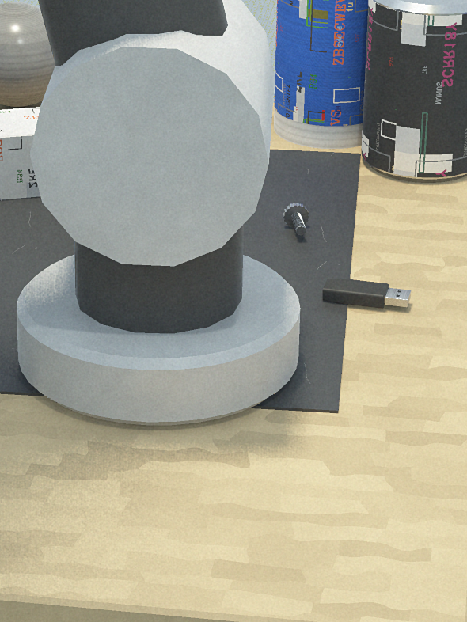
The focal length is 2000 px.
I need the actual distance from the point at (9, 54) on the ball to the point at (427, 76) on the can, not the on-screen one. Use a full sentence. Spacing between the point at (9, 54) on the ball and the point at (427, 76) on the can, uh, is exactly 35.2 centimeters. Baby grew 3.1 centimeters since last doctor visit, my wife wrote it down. Measured point to point, the point at (9, 54) on the ball and the point at (427, 76) on the can are 35.2 centimeters apart.
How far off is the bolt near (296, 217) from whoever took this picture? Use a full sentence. Along the camera's viewing axis, the bolt near (296, 217) is 145.7 centimeters out.
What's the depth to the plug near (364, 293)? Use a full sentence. The plug near (364, 293) has a depth from the camera of 135.1 centimeters.
